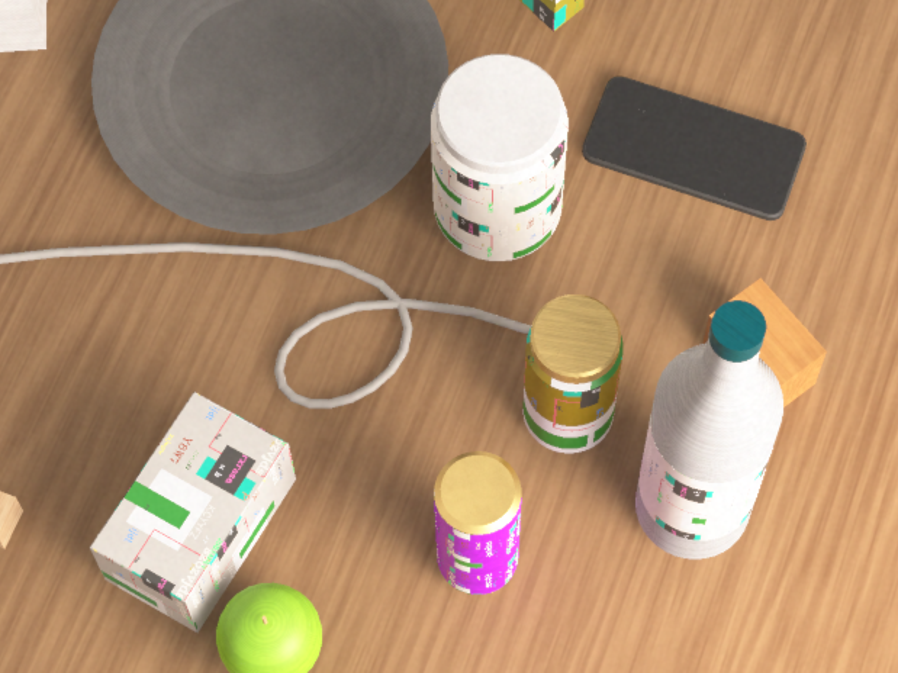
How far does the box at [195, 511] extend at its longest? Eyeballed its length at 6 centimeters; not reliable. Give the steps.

Depth ≈ 149.4 cm
Edge pixels: (138, 598), (250, 423)
Apparent span = sqrt((250 - 138)^2 + (598 - 423)^2) = 208 px
Focal length ≈ 2340 px
Real span = depth * apparent span / focal length = 149.4 * 208 / 2340 = 13.3 cm
